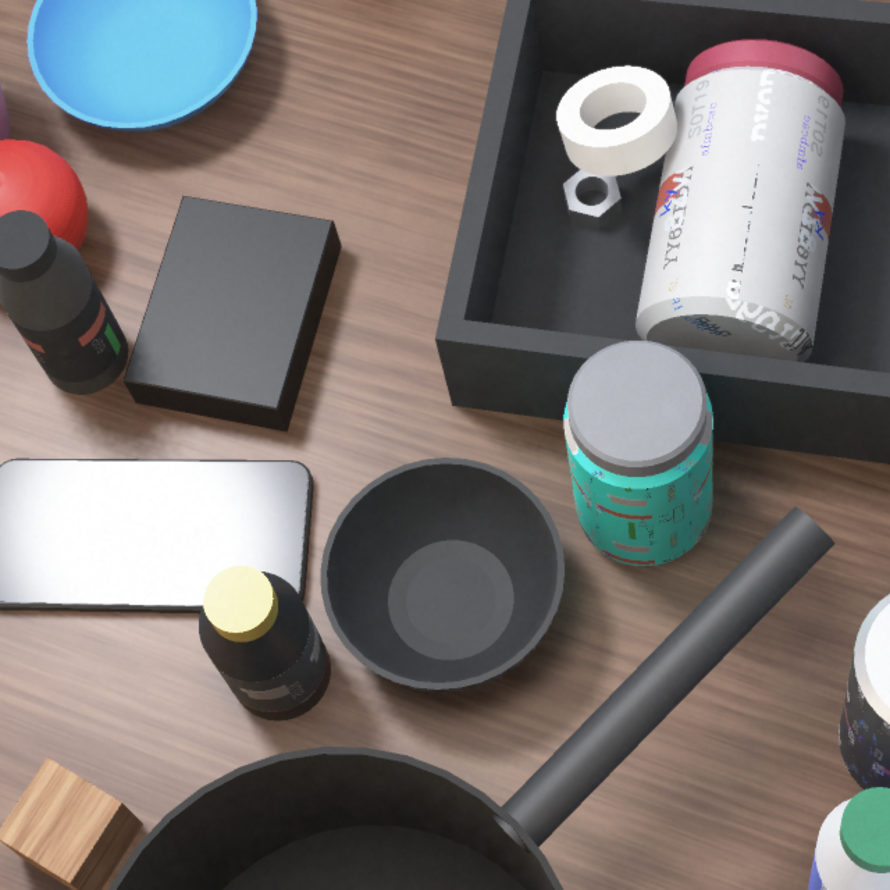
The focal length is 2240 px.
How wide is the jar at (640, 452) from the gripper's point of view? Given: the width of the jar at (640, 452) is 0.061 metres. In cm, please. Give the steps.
True size = 6.1 cm (as stated)
There's nothing to calculate: the width is 6.1 cm.
